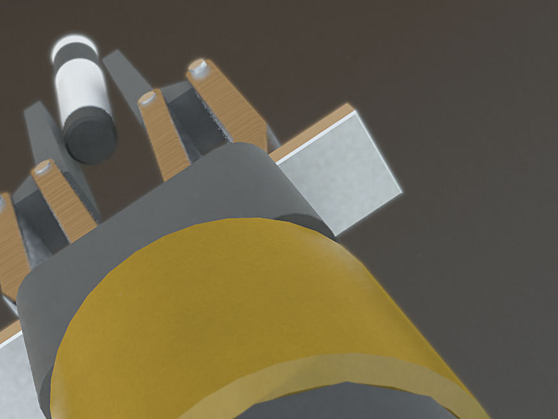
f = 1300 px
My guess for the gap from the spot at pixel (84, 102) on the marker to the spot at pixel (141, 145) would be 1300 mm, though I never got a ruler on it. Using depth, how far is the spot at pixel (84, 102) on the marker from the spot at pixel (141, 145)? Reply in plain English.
approx 1741 mm
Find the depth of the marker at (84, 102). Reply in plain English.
Looks like 363 mm.
